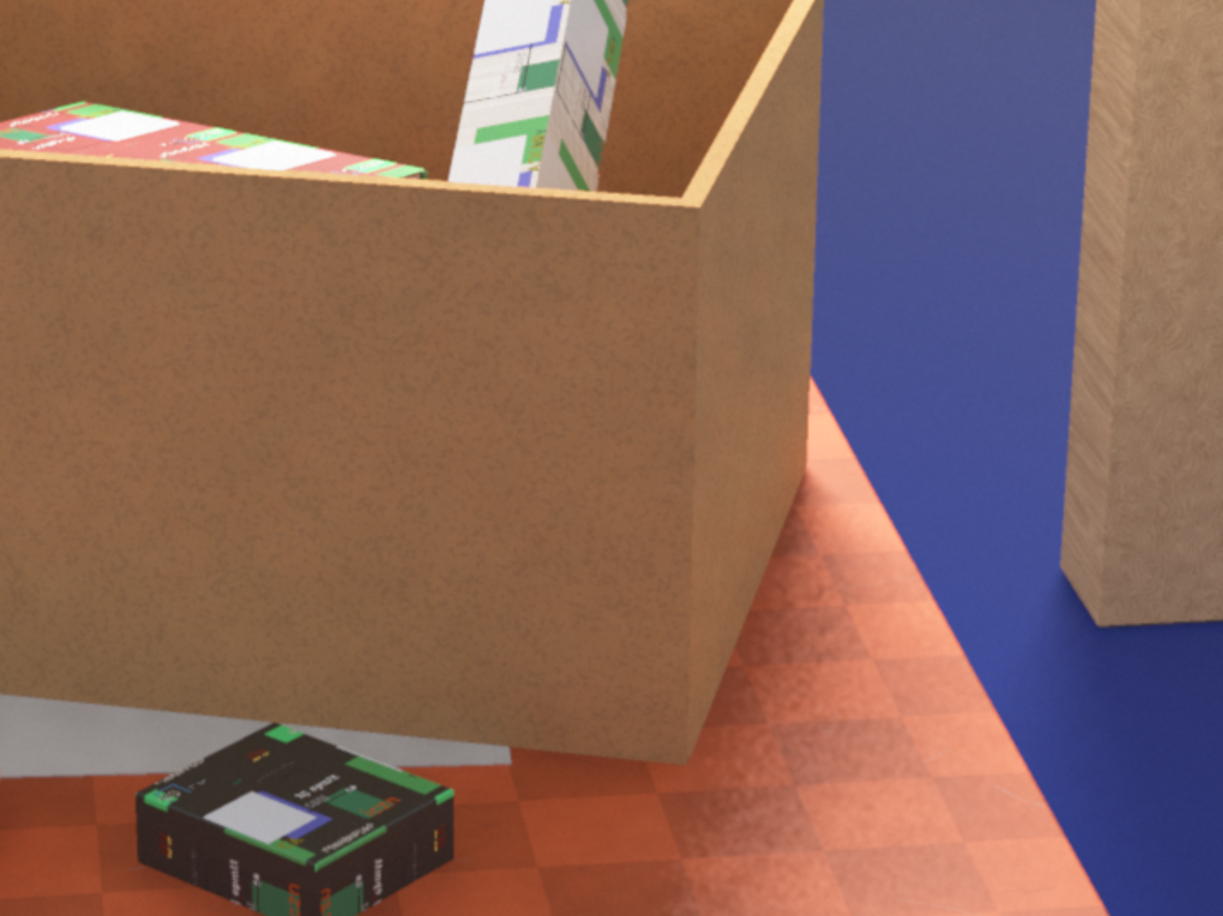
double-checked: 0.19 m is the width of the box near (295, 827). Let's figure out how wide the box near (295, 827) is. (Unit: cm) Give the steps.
True size ≈ 19.0 cm (as stated)
Answer: 19.0 cm
